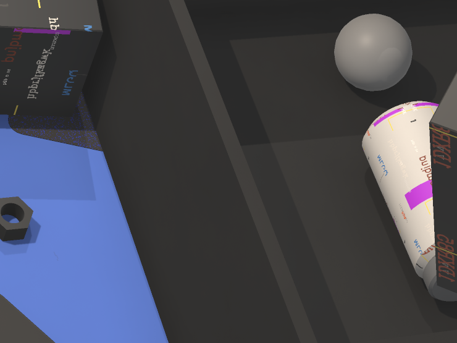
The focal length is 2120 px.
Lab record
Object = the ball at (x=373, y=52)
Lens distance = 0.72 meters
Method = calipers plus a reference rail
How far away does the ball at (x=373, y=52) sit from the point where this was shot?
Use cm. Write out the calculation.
Depth = 72.0 cm (from the question)
So the depth is 72.0 cm.
